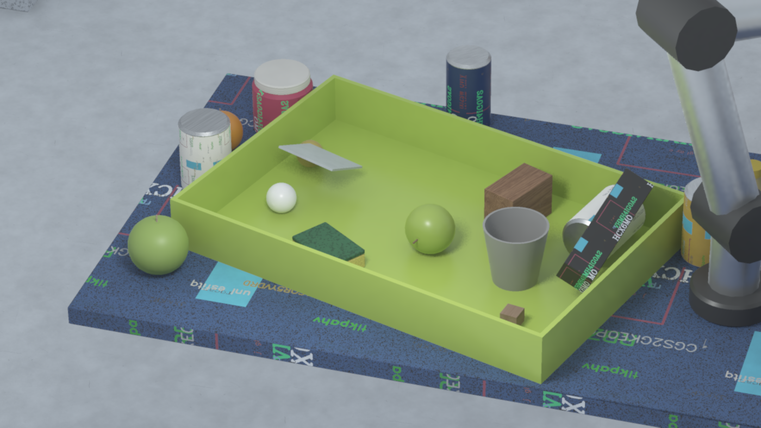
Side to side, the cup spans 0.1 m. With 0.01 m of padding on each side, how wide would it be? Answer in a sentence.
That comes to 0.12 m.
